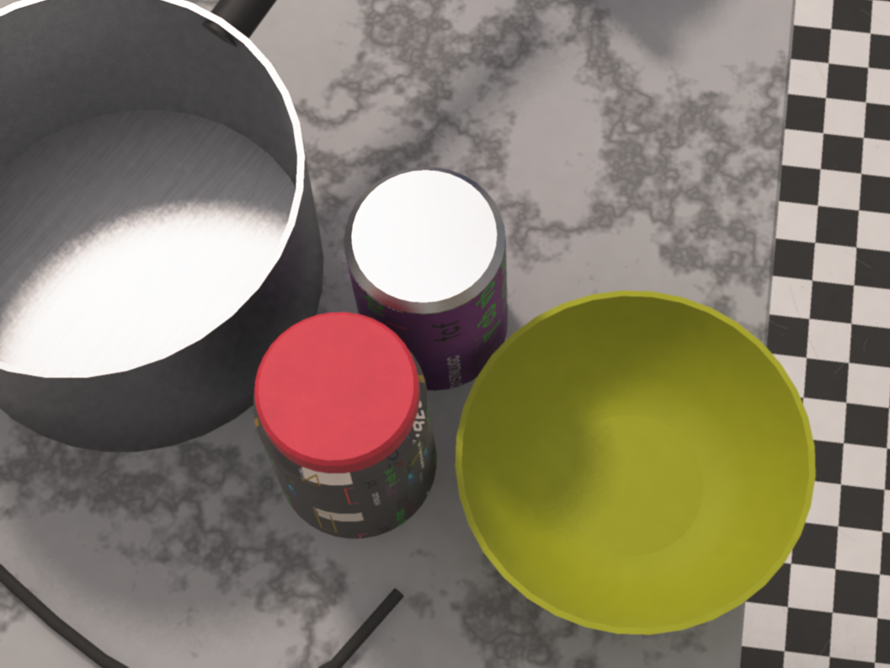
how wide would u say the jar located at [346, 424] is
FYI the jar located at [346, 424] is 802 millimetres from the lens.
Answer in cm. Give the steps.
Depth = 80.2 cm (given)
Endpoints: (261, 439), (429, 411)
Size in pixels = √((429 − 261)² + (439 − 411)²) = 170 px
Focal length ≈ 1810 px
True size = depth × size in pixels / focal length = 80.2 × 170 / 1810 = 7.5 cm
